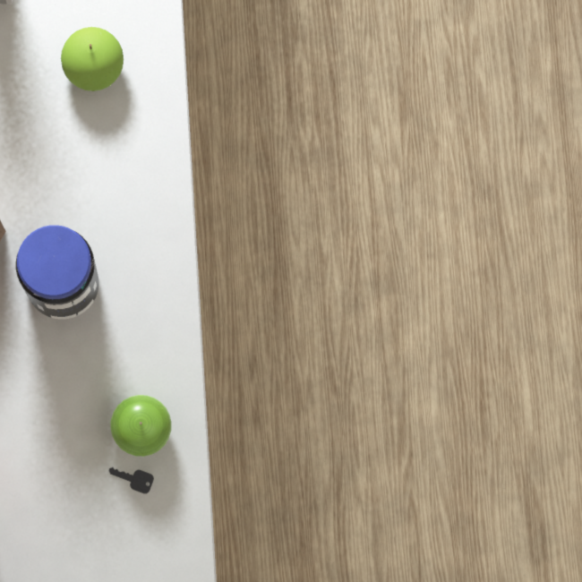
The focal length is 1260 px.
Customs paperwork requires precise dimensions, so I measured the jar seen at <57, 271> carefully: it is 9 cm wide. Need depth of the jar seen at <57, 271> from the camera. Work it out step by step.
Actual span ≈ 9.0 cm, as given
Endpoints: (24, 288), (92, 254)
Span in the image = √((92 - 24)² + (288 - 254)²) = 76 px
Depth = focal length × actual span / span in the image = 1260 × 9.0 / 76 = 149.2 cm
